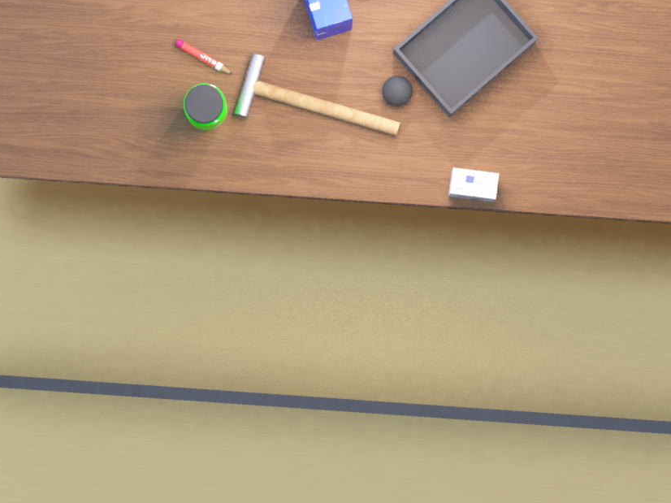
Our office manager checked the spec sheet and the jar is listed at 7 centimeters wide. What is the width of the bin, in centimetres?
21
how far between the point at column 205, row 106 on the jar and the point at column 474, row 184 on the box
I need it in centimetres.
48
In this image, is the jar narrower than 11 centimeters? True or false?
True
